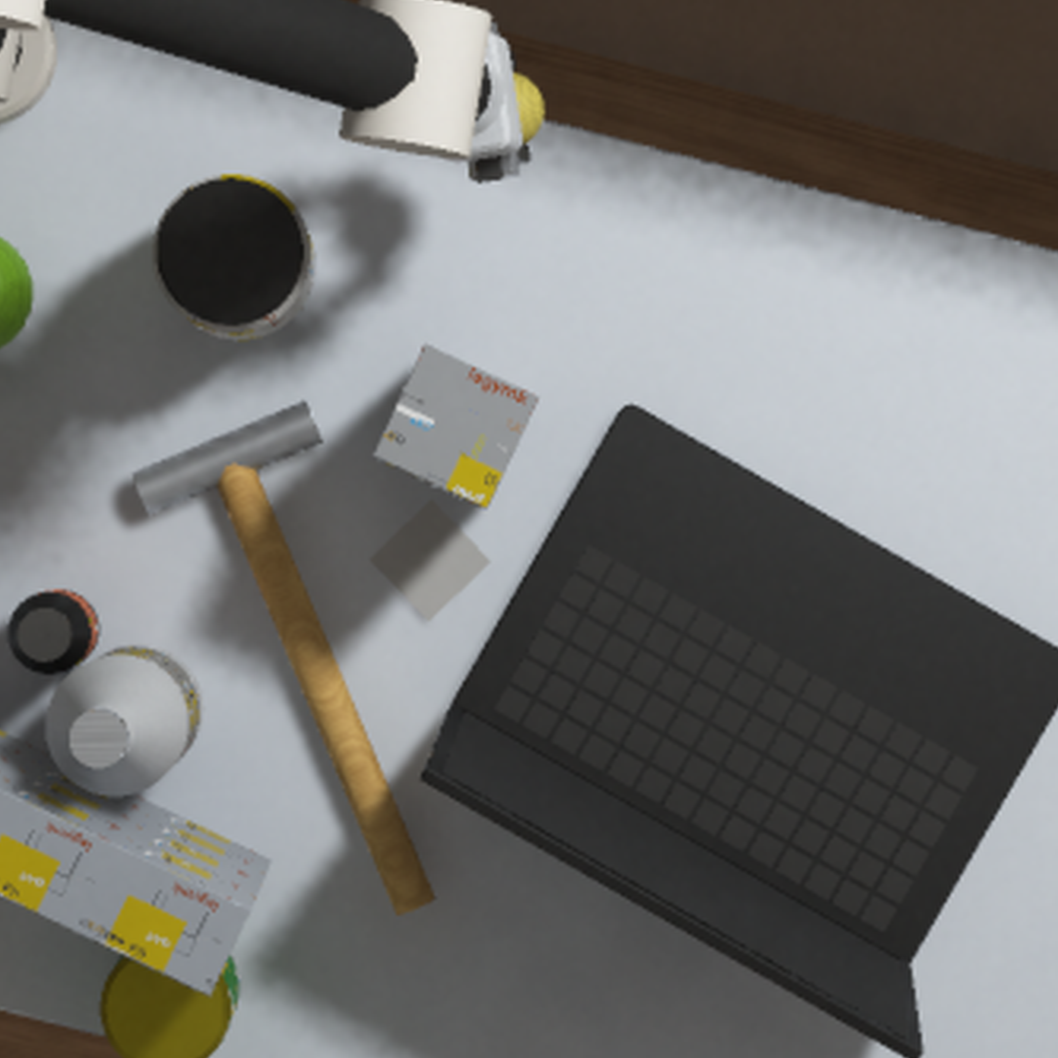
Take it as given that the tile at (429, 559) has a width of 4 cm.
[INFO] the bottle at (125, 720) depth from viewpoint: 170 cm
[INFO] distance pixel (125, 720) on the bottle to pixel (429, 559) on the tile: 26 cm
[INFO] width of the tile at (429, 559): 4 cm
